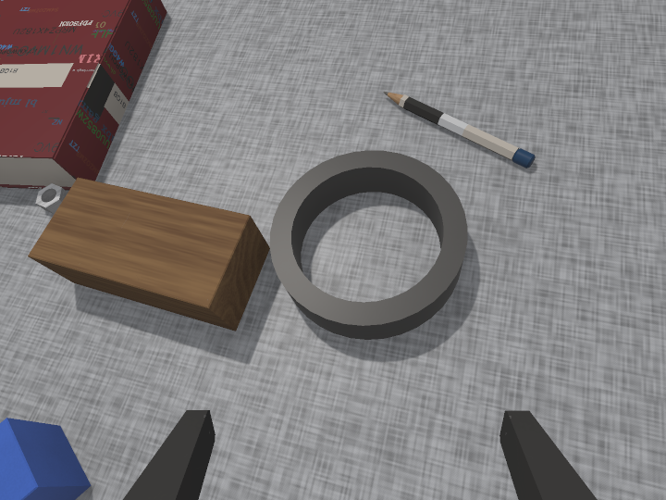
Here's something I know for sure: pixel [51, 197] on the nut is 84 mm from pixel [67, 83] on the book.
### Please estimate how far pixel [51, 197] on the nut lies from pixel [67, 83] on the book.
84 mm

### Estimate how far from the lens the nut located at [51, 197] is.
341 mm

